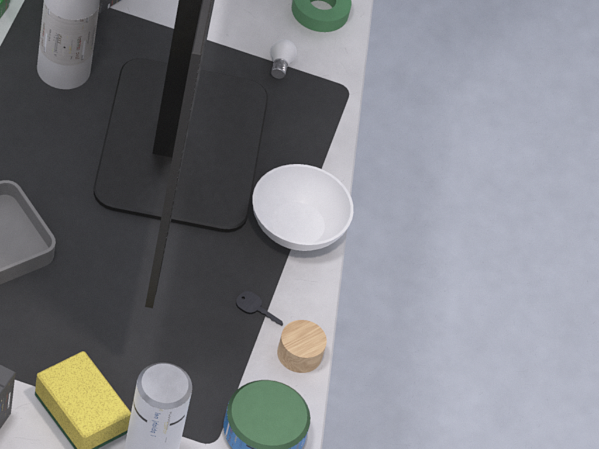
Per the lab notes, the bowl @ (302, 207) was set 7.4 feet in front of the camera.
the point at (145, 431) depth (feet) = 6.5
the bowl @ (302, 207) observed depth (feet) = 7.4
